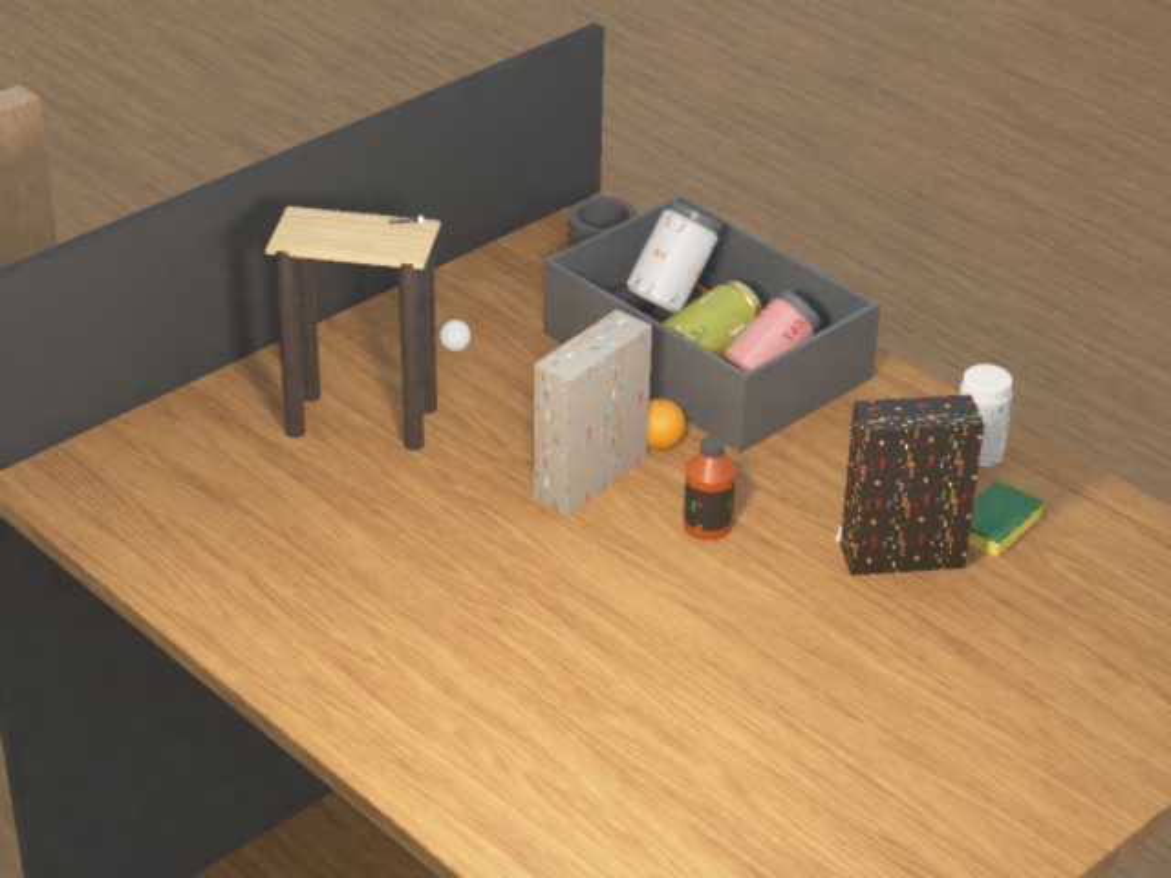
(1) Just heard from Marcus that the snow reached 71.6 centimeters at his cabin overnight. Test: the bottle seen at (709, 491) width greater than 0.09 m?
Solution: No
